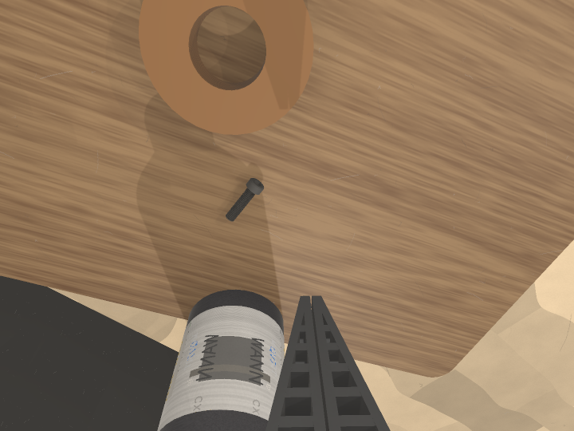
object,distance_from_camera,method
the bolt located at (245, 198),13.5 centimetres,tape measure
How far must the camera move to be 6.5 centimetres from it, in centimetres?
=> 7 centimetres.
